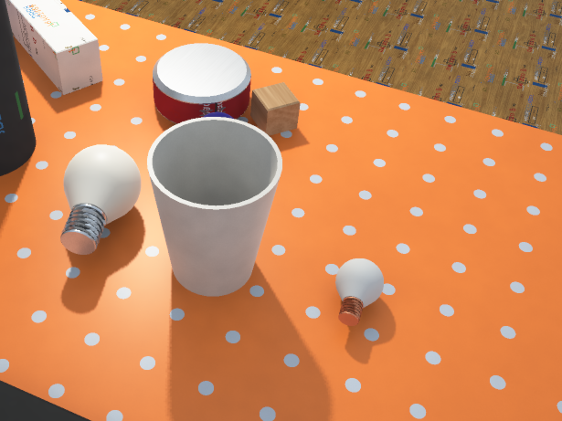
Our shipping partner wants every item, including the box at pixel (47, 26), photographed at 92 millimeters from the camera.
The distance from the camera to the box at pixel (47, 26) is 608 millimeters.
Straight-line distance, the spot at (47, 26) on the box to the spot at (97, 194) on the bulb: 215 millimeters.
